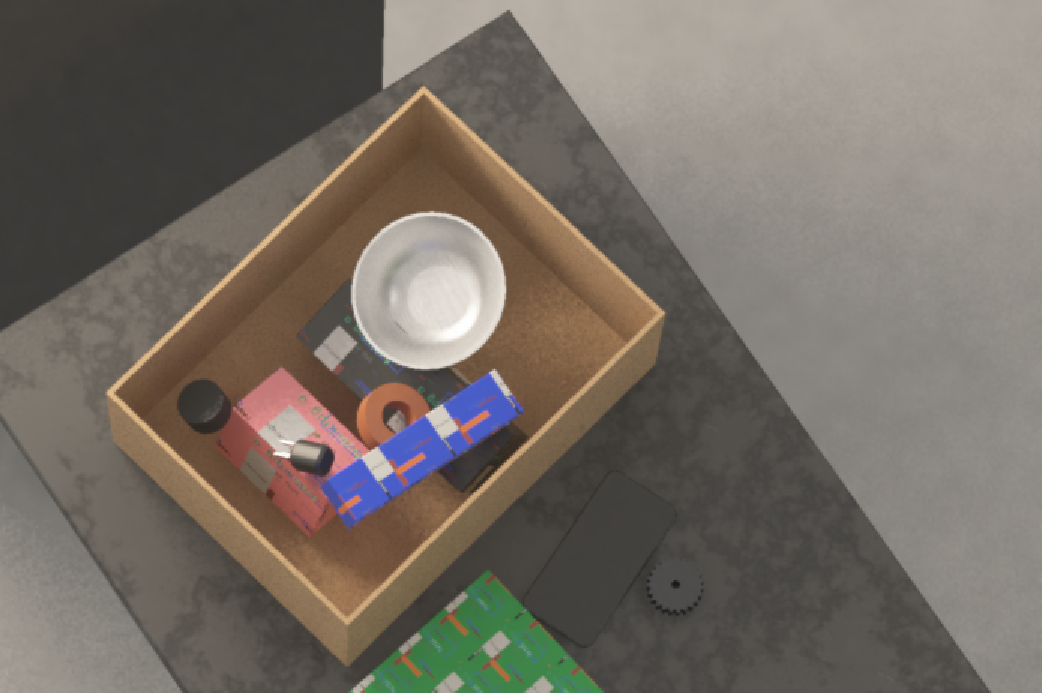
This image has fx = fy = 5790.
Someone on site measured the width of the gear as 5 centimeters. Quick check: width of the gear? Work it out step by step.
Actual span ≈ 5.0 cm, as given
There's nothing to calculate: the width is 5.0 cm.
